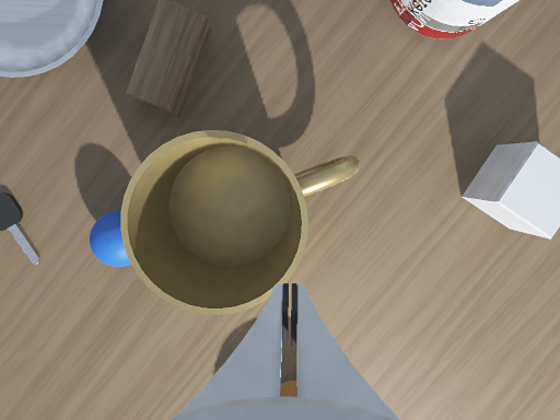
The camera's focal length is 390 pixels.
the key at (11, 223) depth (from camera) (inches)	9.9
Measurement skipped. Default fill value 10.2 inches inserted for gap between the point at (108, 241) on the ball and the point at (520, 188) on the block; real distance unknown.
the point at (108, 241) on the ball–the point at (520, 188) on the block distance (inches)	9.4
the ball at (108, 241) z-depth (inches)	8.9
